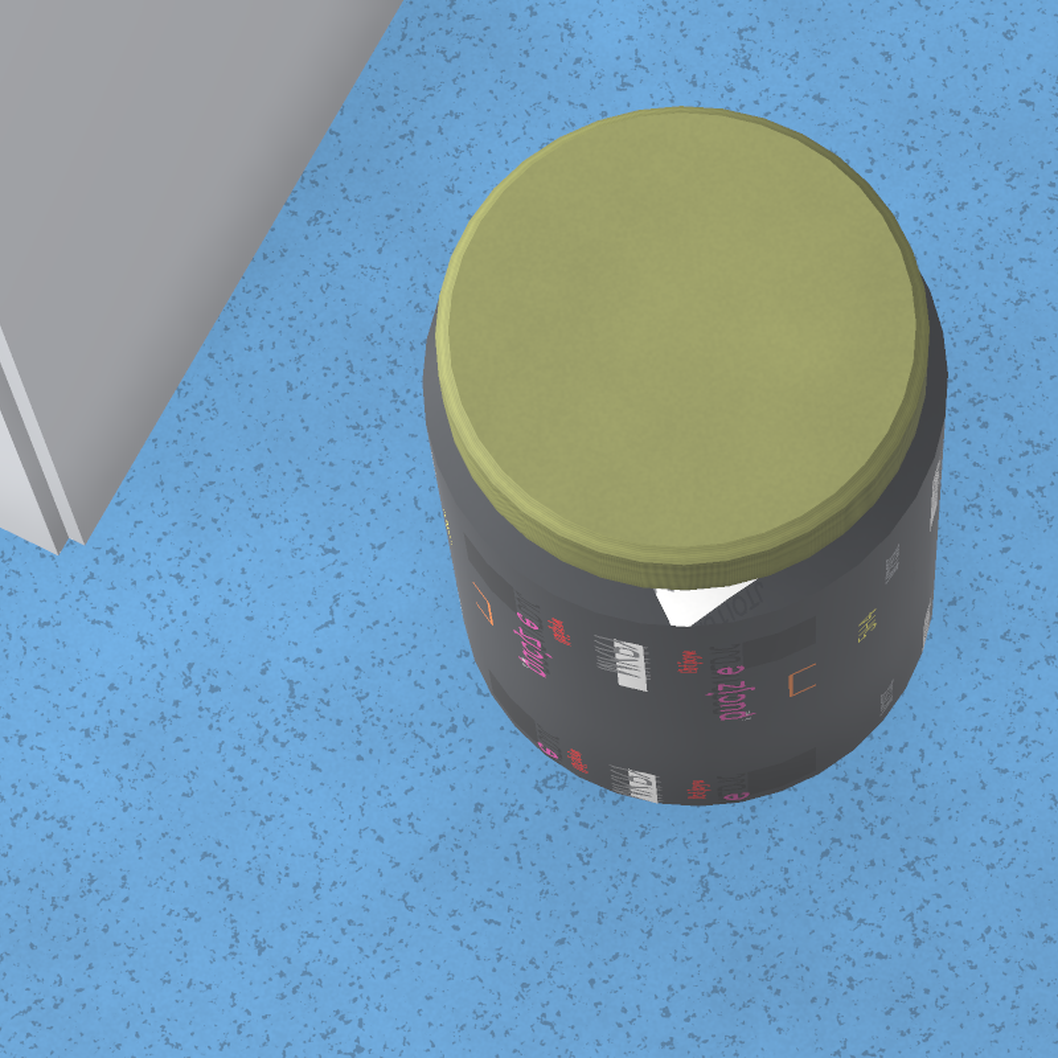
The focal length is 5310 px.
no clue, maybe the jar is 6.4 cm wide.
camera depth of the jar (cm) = 75.6
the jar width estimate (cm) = 7.5
